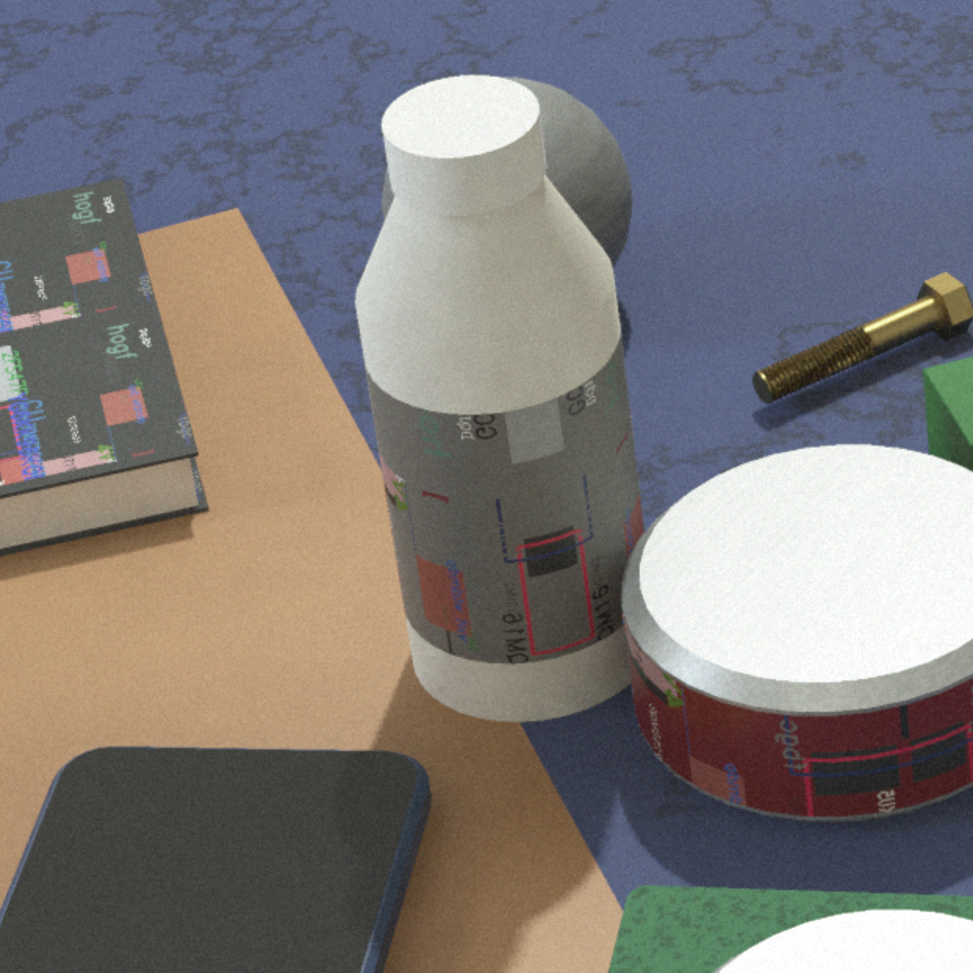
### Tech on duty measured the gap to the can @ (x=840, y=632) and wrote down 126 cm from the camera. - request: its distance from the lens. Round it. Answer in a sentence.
It's 126 cm away.

